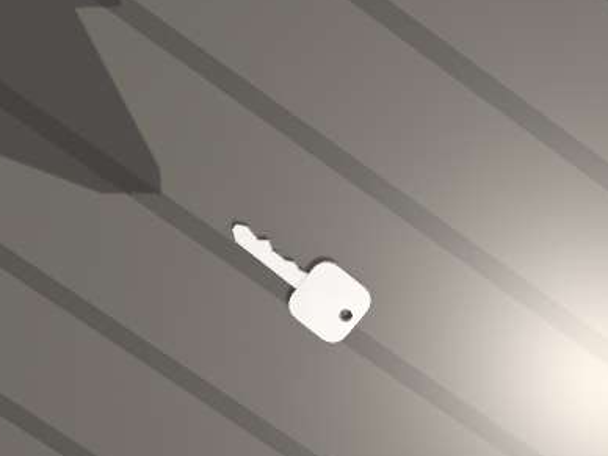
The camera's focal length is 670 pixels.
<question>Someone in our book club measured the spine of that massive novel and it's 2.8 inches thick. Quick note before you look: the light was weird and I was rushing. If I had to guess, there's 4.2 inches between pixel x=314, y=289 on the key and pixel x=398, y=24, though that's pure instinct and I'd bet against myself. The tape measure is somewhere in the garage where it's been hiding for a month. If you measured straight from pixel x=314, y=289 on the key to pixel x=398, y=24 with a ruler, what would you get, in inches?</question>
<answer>3.2 inches</answer>
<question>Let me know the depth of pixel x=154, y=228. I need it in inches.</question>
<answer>8.3 inches</answer>
